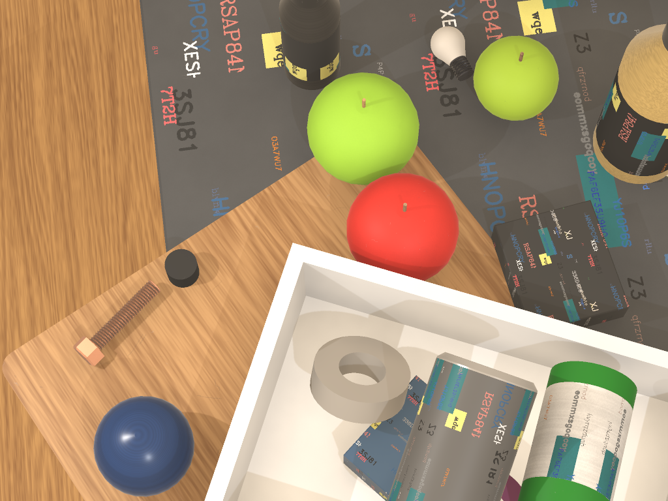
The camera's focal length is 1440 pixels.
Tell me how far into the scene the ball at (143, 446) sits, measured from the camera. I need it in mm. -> 931 mm, roughly.
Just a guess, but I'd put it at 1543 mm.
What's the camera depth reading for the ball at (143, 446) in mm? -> Close to 931 mm.
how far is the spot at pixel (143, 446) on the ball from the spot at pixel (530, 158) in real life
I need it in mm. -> 360 mm or so.
